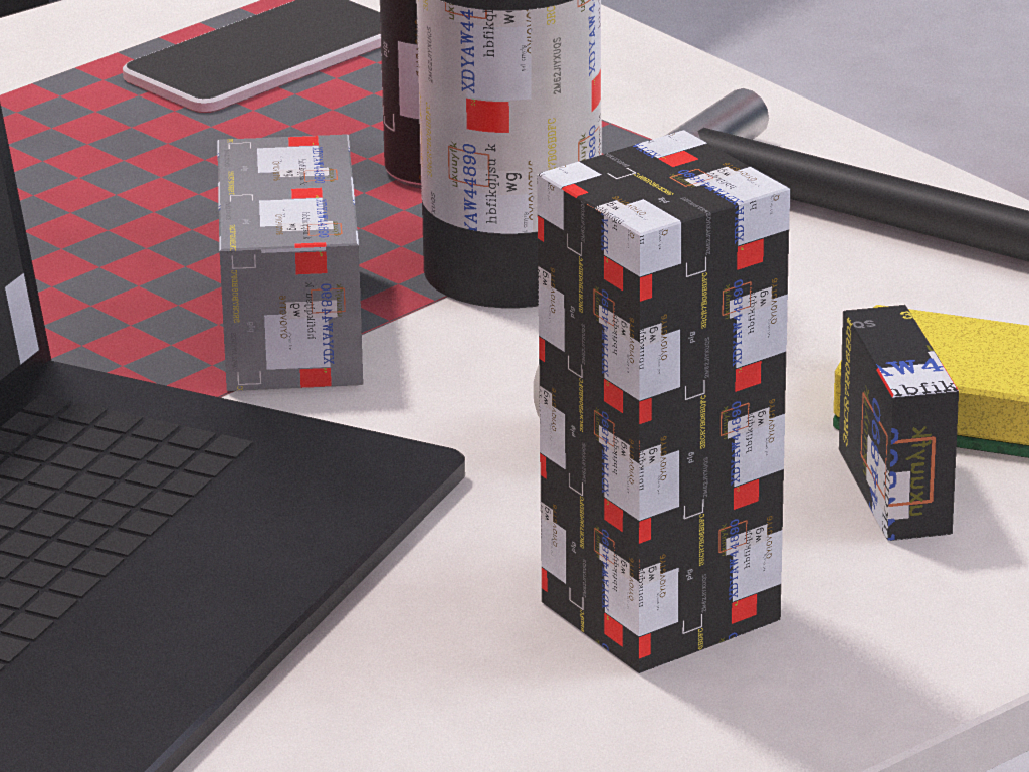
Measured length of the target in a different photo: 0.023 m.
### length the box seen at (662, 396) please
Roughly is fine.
approx. 0.2 m

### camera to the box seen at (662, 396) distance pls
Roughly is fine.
approx. 1.6 m

